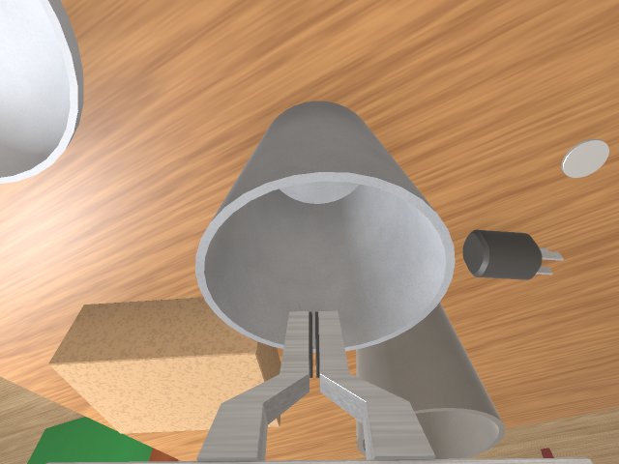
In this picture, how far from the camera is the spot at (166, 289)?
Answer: 26.9 centimeters
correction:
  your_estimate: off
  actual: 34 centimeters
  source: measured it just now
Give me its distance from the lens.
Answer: 34 centimeters
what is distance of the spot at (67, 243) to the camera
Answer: 30.2 centimeters
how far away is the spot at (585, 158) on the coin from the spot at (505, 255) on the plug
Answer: 8.6 centimeters
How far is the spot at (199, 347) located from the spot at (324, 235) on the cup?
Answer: 15 centimeters
